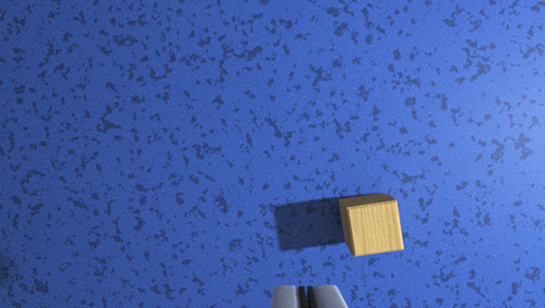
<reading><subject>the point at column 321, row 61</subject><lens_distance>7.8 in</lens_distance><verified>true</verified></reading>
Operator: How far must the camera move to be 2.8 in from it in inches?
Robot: 5 in
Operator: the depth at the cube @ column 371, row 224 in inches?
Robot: 6.9 in
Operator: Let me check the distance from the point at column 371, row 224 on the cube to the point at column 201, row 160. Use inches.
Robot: 4.1 in
